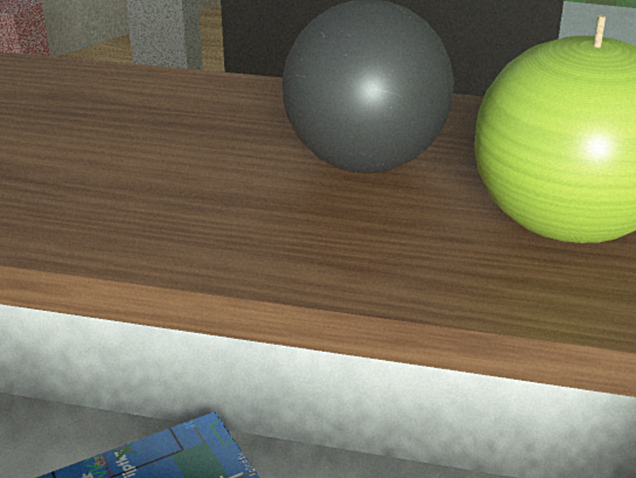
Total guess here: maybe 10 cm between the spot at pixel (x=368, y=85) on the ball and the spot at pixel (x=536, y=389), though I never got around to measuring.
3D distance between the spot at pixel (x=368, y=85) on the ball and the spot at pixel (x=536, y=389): 16 cm
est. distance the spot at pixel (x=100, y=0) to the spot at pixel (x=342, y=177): 383 cm
